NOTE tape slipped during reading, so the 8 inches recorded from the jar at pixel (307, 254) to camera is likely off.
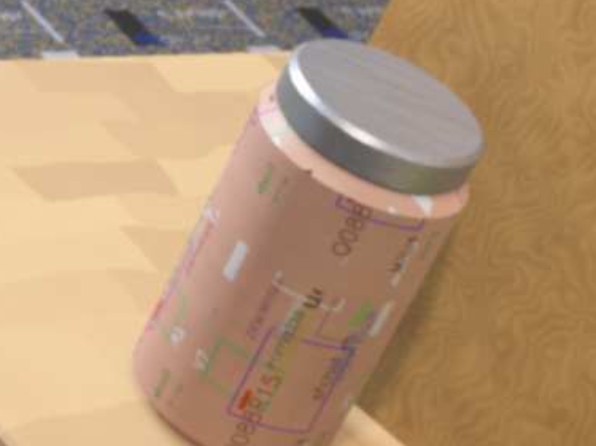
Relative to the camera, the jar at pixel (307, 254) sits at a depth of 32 inches.
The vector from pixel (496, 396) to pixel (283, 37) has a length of 91 inches.
